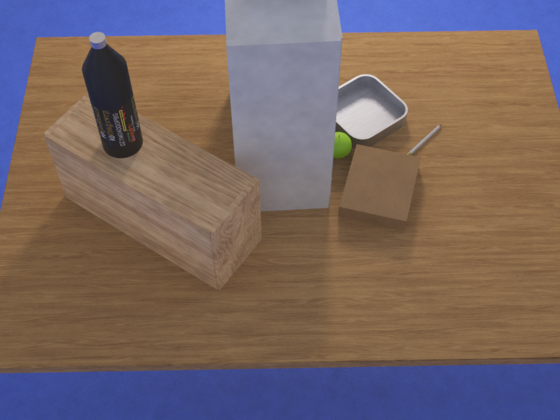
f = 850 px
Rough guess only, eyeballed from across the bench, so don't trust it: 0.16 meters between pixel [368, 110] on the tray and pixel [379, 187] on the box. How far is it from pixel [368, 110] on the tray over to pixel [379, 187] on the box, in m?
roughly 0.28 meters
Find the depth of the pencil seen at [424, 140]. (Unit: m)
Its depth is about 2.15 meters.
